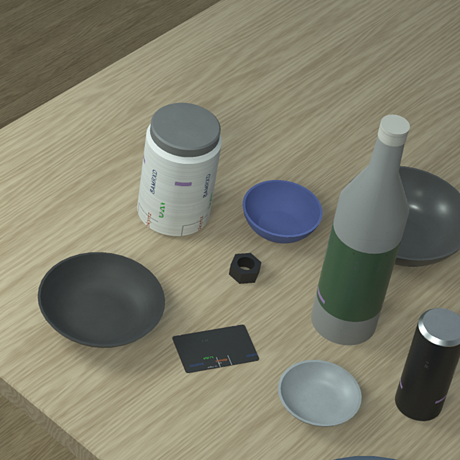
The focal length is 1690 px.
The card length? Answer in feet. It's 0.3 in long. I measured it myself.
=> I think there's been a mix-up: it looks like 0.3 feet, not 0.3 in.
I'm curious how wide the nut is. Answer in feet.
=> 0.1 feet
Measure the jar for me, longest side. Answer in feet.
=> 0.5 feet
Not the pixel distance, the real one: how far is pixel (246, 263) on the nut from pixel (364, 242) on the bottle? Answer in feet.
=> 0.7 feet
